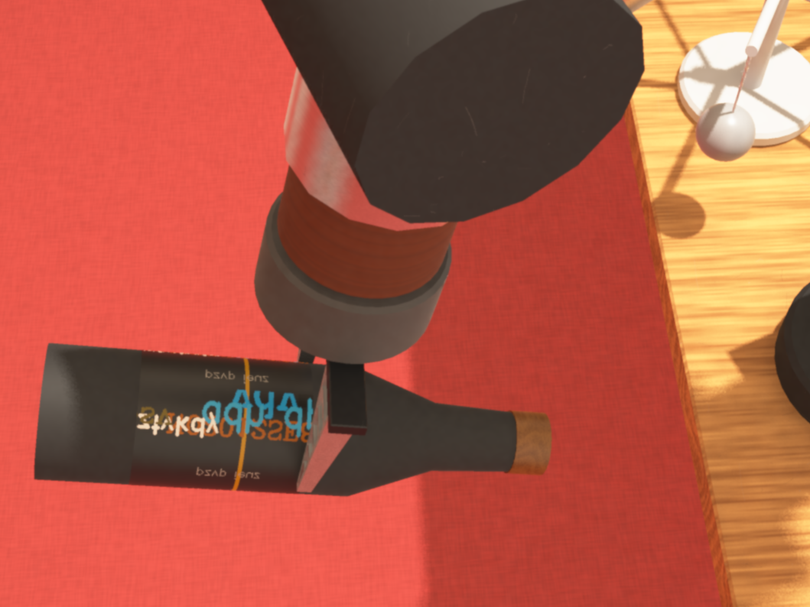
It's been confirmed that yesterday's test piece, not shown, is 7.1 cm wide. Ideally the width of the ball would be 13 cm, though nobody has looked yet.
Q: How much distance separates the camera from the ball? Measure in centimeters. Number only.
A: 89.2
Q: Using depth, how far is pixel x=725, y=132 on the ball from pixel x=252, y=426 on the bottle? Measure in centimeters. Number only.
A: 43.1
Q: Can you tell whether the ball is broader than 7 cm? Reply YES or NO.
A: NO
